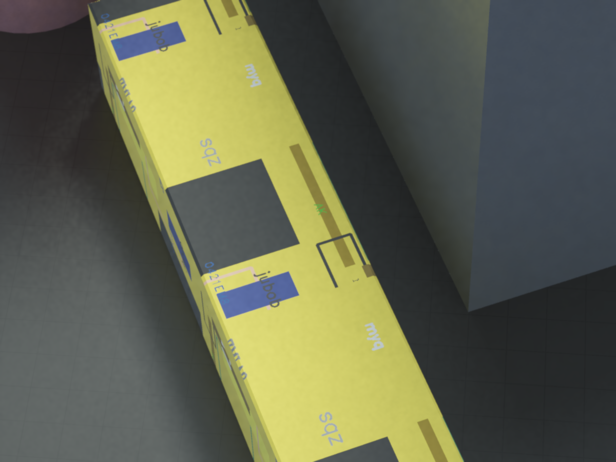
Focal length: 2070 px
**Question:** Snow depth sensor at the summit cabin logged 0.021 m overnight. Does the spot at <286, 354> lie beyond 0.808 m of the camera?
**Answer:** no

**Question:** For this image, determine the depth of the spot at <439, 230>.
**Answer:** 0.596 m

